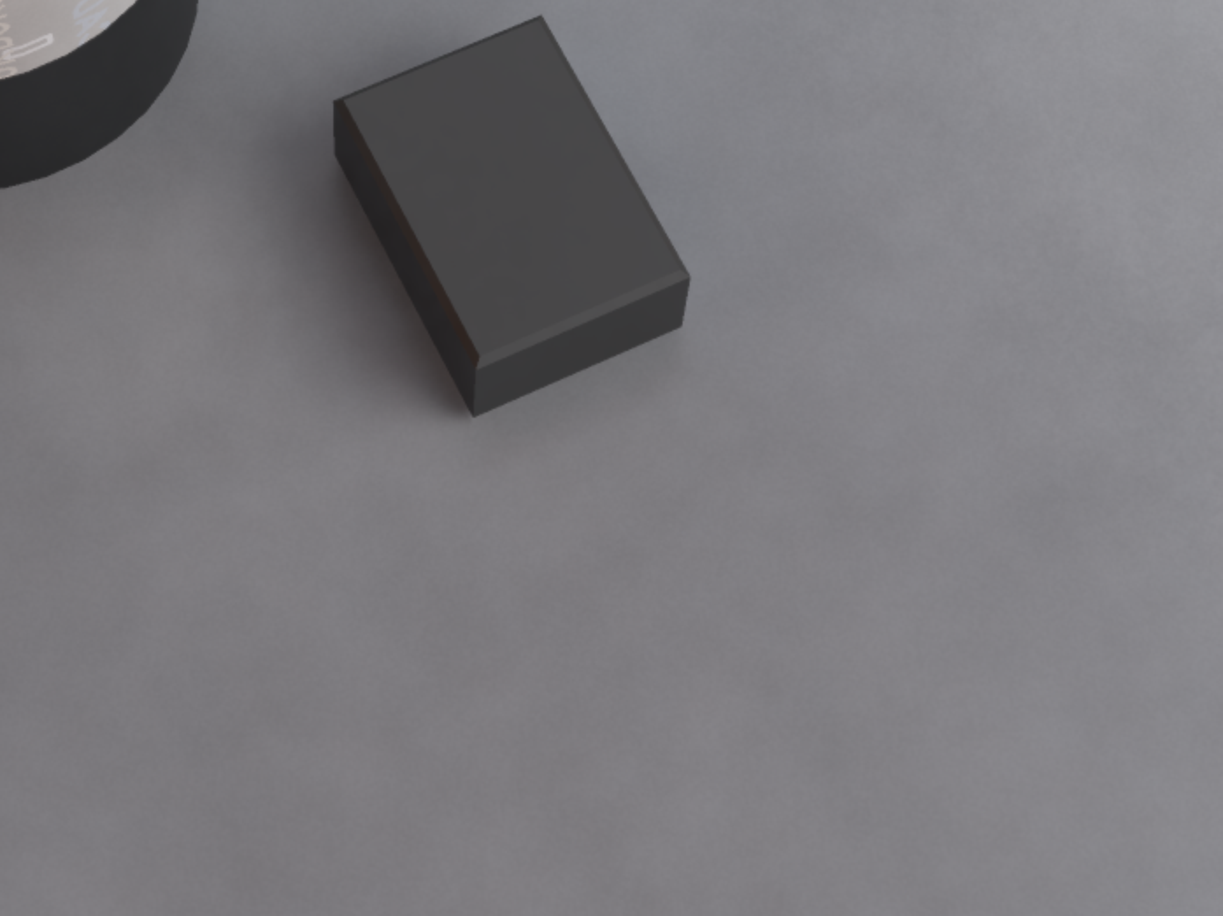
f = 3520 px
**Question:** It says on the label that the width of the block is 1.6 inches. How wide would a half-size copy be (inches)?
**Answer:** 0.8 inches.

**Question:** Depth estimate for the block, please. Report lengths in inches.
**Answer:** 22.3 inches.

